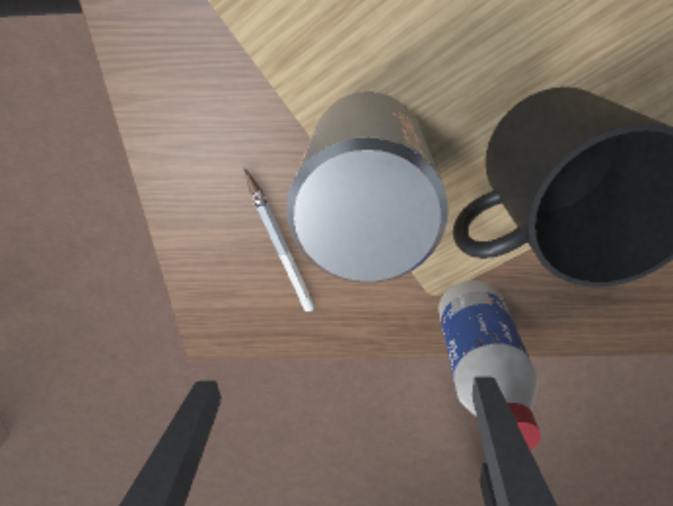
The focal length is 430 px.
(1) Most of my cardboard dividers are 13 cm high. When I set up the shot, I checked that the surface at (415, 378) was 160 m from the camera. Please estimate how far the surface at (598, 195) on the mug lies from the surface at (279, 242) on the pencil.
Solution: ~22.6 cm
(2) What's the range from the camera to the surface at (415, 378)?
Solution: It looks closer to 160.9 cm, so I'd double-check that 160 m.
